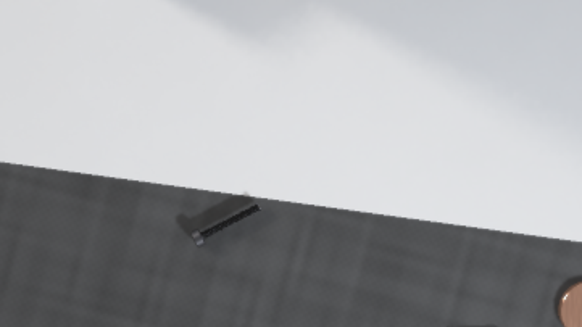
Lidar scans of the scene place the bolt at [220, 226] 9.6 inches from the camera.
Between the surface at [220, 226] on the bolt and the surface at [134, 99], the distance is 2.1 inches.
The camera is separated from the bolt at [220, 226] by 9.6 inches.
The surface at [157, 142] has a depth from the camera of 9.6 inches.
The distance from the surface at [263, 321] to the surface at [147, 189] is 2.5 inches.
